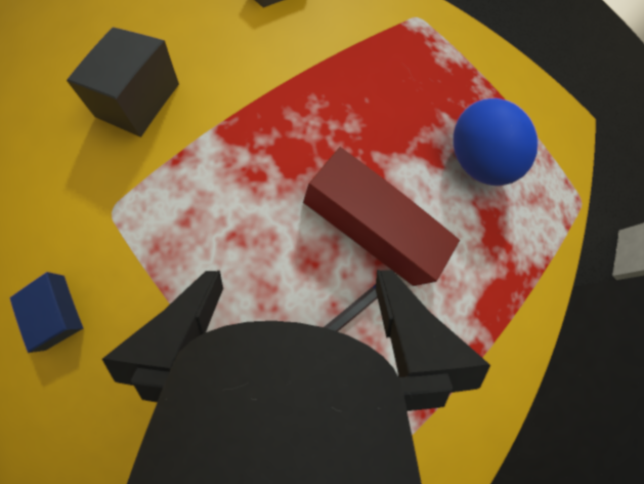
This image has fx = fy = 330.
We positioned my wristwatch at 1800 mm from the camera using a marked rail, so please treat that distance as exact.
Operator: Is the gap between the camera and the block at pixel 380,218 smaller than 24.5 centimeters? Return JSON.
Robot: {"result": true}
